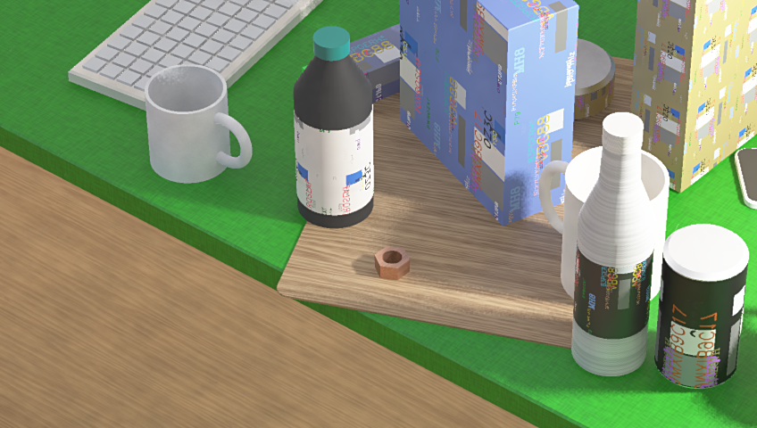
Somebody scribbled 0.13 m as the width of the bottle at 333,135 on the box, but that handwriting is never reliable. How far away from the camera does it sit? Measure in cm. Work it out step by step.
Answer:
Real size ≈ 6.4 cm
Endpoints: (295, 128), (372, 125)
Size in the image = √((372 − 295)² + (128 − 125)²) = 77 px
Focal length ≈ 2720 px
Depth = focal length × real size / size in the image = 2720 × 6.4 / 77 = 226.1 cm
